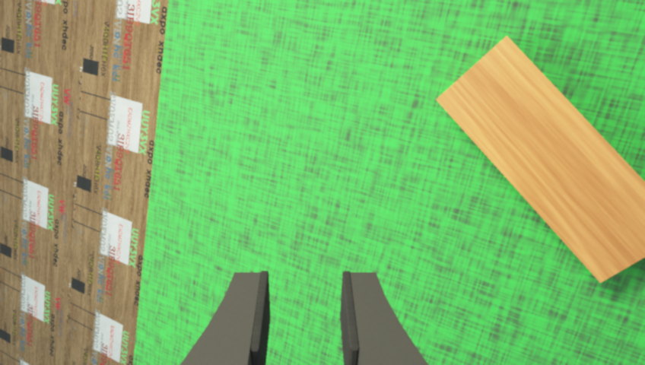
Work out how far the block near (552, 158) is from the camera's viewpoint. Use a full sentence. Relative to the camera, the block near (552, 158) sits at a depth of 19.5 cm.
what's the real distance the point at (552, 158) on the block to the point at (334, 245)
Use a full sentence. In the real scene, the point at (552, 158) on the block and the point at (334, 245) are separated by 12.6 cm, point to point.
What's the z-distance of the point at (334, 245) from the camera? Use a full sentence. The point at (334, 245) is at a depth of 26.6 cm.
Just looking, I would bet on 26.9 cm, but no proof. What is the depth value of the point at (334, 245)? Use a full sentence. In camera coordinates, the point at (334, 245) has a depth of 26.6 cm.
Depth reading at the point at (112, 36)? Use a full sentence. The point at (112, 36) is at a depth of 135.3 cm.
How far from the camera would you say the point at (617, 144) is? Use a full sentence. The depth of the point at (617, 144) is 20.2 cm.
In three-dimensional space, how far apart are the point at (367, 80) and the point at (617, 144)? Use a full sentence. A string stretched from the point at (367, 80) to the point at (617, 144) would measure 12 cm.
